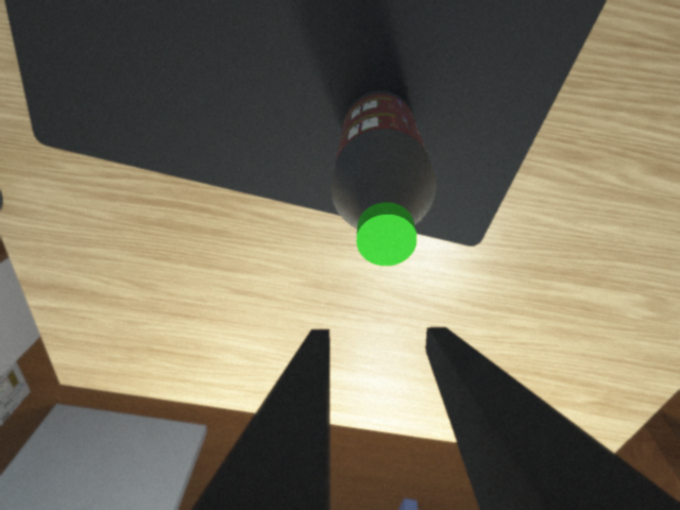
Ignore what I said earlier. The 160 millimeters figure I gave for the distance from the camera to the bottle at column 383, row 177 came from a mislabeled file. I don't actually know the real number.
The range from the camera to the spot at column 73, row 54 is 341 millimeters.
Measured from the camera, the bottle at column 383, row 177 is 208 millimeters away.
